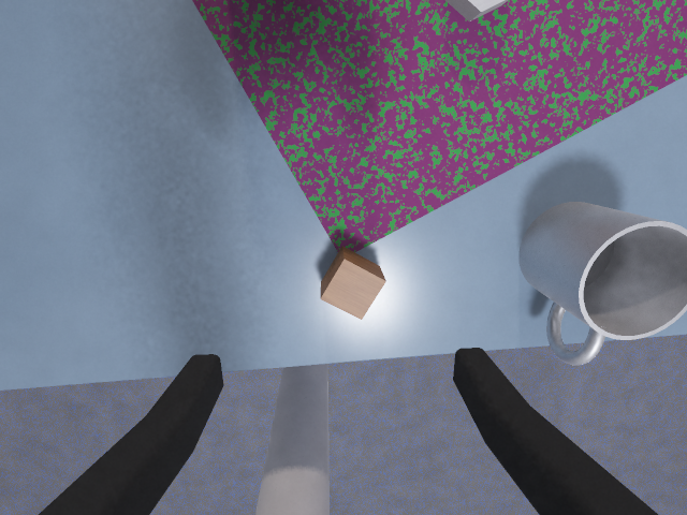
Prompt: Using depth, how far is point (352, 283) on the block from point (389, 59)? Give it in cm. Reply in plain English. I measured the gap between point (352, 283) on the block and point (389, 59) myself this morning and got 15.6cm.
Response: That's given as 15.6cm.

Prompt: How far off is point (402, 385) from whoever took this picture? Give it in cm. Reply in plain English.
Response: That's 123.1cm.

